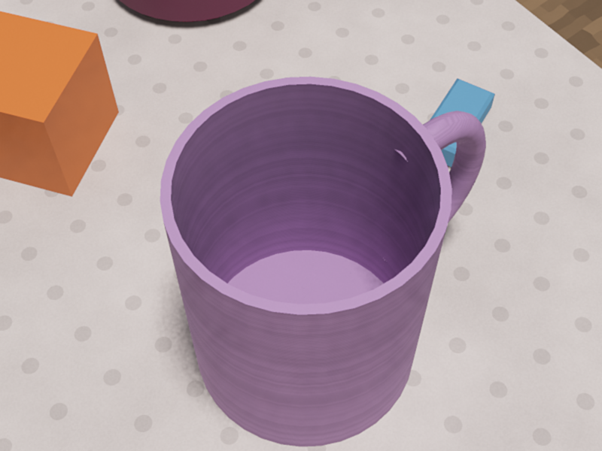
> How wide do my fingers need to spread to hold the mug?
Just about 8.2 cm.
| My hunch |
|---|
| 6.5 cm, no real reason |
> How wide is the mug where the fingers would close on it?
The mug: about 8.2 cm.
